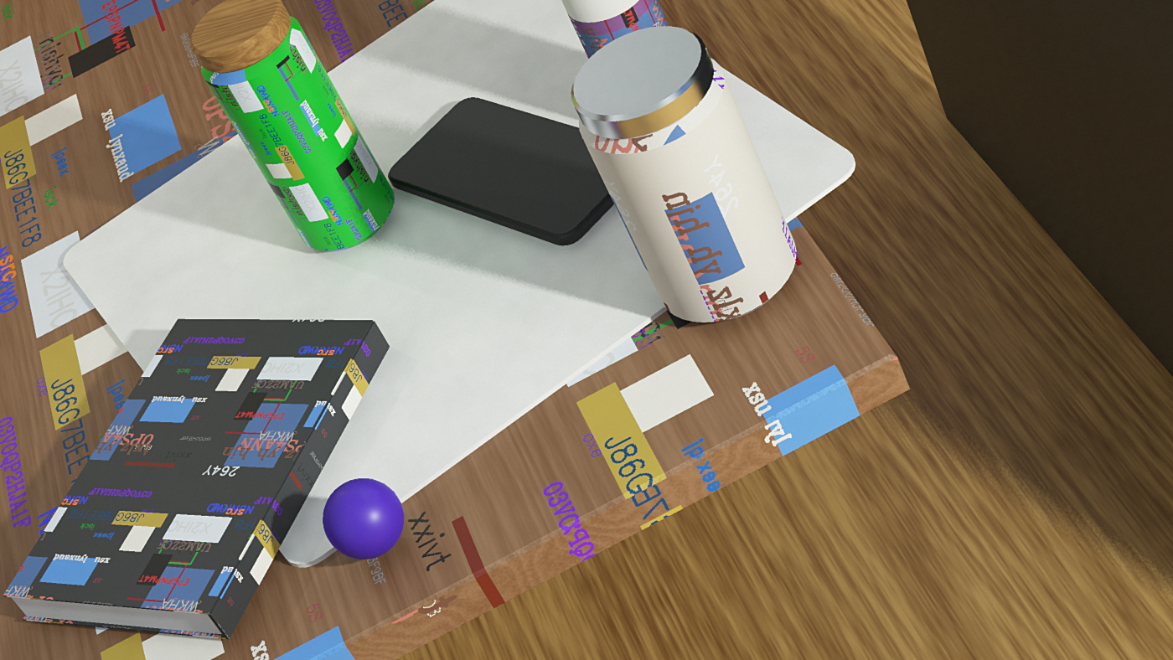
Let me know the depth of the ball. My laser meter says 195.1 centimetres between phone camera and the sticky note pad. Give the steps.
True size ≈ 3.9 cm
Endpoints: (322, 518), (403, 518)
Apparent size = 403 - 322 = 81 px
Focal length ≈ 2290 px
Depth = focal length × true size / apparent size = 2290 × 3.9 / 81 = 110.3 cm
